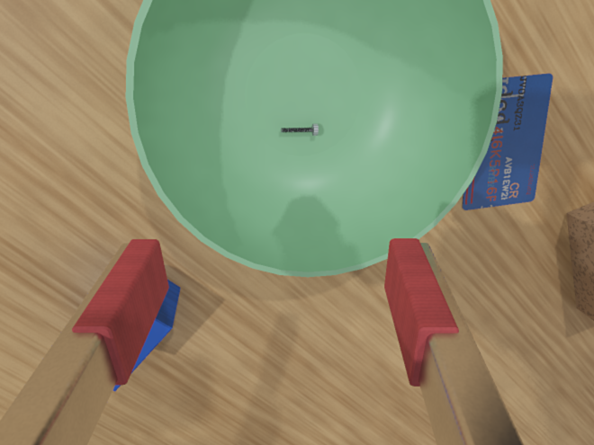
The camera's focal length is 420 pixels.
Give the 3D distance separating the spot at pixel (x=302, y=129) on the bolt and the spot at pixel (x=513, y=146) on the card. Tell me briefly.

Just about 144 millimetres.

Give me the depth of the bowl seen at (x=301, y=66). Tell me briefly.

Approximately 236 millimetres.

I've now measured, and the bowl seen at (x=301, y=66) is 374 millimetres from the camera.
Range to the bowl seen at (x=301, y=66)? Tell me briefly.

The camera is 374 millimetres from the bowl seen at (x=301, y=66).

